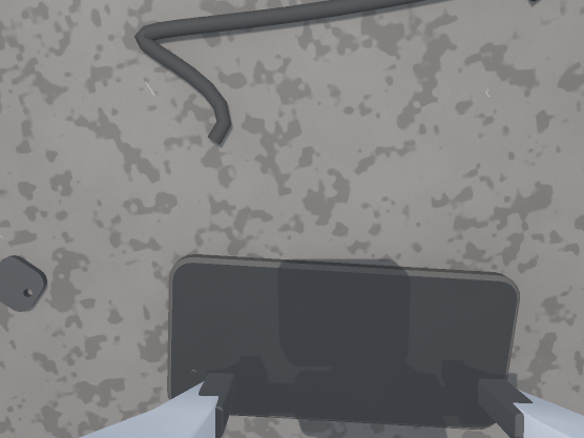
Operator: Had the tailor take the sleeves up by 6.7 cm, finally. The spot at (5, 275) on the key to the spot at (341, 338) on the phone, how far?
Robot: around 15.1 cm
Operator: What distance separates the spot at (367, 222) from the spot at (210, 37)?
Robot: around 10.2 cm
